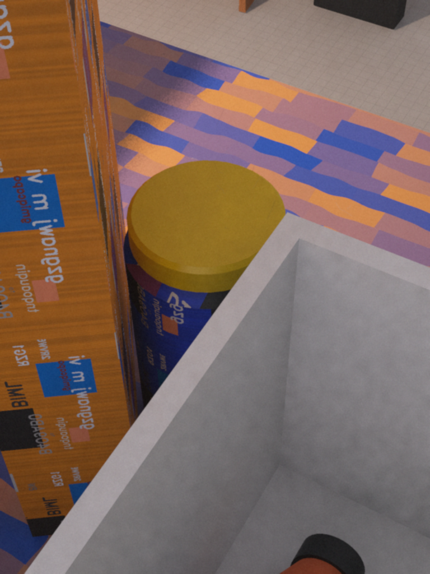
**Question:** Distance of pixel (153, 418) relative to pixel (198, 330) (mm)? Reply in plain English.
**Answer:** Around 97 millimeters.

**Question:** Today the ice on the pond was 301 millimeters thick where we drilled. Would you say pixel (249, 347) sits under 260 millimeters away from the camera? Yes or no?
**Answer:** no

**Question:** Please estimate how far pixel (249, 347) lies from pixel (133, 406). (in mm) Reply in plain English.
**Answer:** Close to 119 millimeters.

